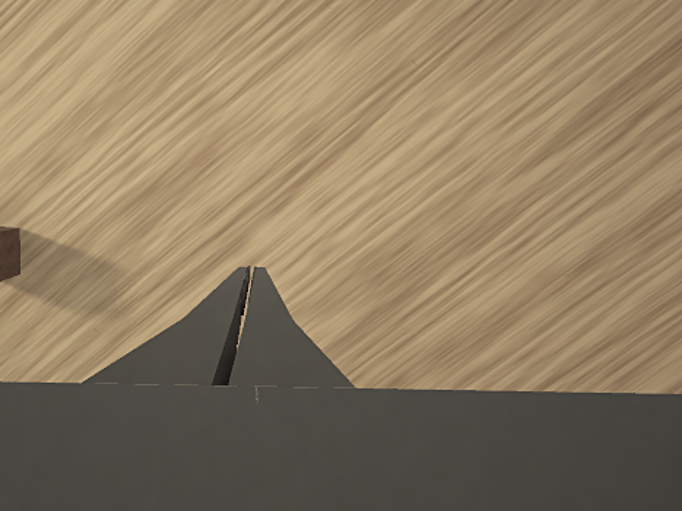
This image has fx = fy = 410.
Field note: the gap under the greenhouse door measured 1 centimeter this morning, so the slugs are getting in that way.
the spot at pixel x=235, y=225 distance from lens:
19 centimeters
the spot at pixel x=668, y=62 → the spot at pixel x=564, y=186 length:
7 centimeters
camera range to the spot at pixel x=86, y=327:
19 centimeters
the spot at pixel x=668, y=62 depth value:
18 centimeters
